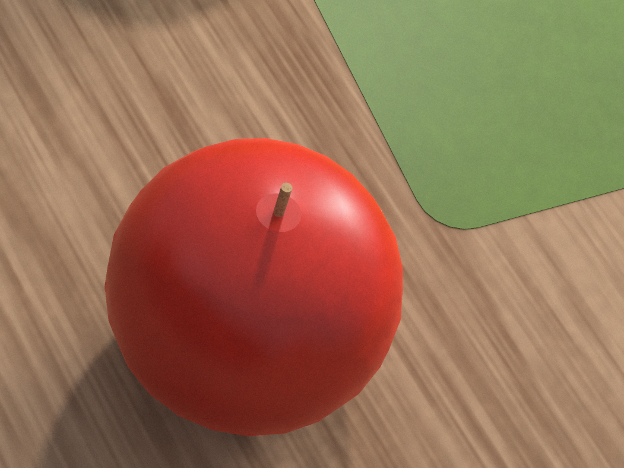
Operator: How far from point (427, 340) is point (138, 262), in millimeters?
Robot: 98 millimeters
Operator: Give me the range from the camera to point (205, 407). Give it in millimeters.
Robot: 343 millimeters
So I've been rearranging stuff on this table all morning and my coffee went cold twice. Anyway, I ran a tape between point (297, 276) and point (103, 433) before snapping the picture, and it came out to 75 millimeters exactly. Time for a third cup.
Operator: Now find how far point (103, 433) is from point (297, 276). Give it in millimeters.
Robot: 75 millimeters
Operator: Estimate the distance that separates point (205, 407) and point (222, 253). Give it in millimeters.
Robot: 38 millimeters
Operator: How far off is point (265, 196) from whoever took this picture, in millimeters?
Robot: 339 millimeters
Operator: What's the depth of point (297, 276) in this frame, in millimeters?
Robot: 332 millimeters
